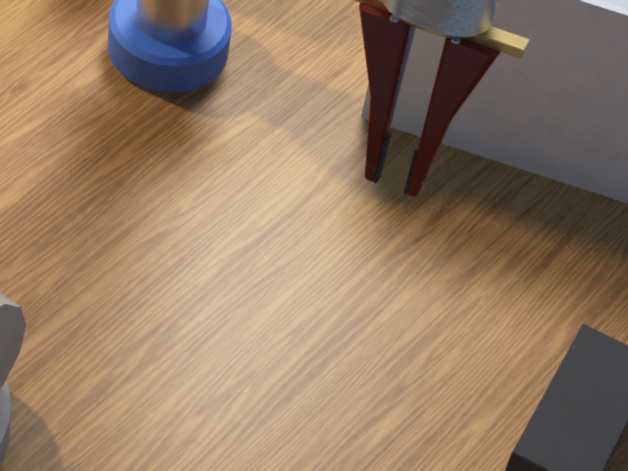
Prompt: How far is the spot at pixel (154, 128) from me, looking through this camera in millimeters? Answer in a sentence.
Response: The z-distance from the camera to the spot at pixel (154, 128) is 1363 mm.

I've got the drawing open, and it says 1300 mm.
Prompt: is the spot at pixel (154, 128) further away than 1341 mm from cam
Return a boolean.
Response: False

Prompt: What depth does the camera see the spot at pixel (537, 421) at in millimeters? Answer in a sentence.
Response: The camera is separated from the spot at pixel (537, 421) by 1126 mm.

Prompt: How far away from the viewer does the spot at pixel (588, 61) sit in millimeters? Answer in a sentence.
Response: The range from the camera to the spot at pixel (588, 61) is 1229 mm.

